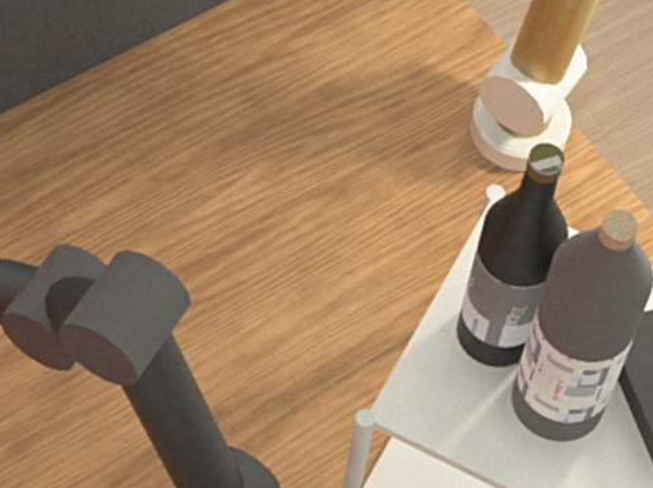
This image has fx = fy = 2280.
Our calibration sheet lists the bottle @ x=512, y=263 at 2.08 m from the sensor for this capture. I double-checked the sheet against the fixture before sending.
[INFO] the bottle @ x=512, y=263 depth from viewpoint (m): 2.08
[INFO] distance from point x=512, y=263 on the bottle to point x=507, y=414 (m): 0.2
